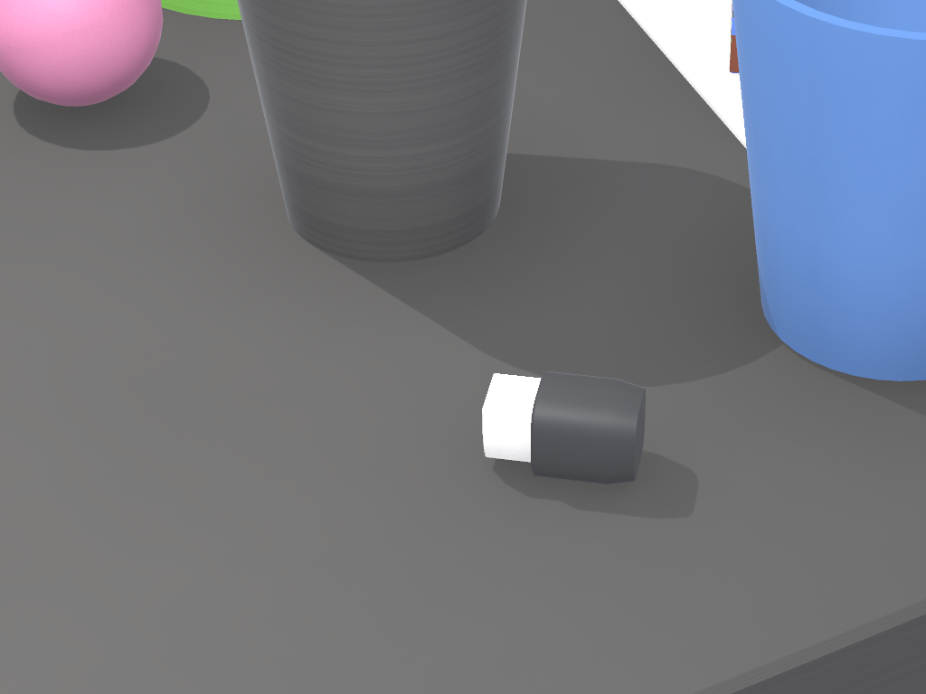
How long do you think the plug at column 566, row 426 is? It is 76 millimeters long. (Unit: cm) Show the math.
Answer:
Actual size = 7.6 cm (your figure)
Answer: 7.6 cm
